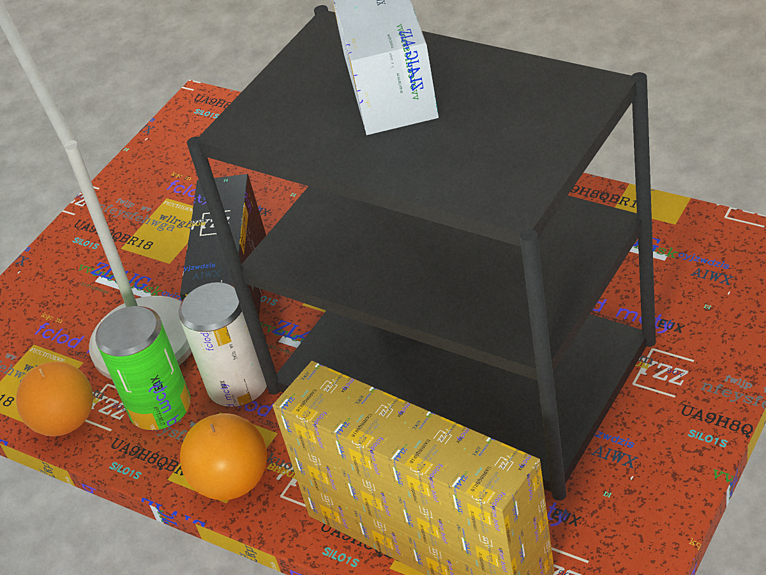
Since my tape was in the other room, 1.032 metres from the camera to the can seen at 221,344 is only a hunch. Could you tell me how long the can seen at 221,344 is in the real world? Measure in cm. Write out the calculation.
Depth ≈ 140.9 cm
Endpoints: (201, 285), (241, 405)
Size in the image = sqrt((241 - 201)^2 + (405 - 285)^2) = 126 px
Focal length ≈ 1410 px
Physical size = depth * size in the image / focal length = 140.9 * 126 / 1410 = 12.6 cm
